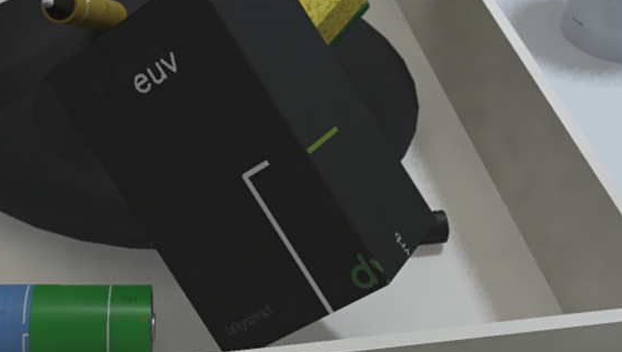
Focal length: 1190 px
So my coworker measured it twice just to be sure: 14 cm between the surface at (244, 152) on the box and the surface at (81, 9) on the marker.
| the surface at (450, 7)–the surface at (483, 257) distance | 11.4 cm |
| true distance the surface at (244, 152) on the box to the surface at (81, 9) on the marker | 14 cm |
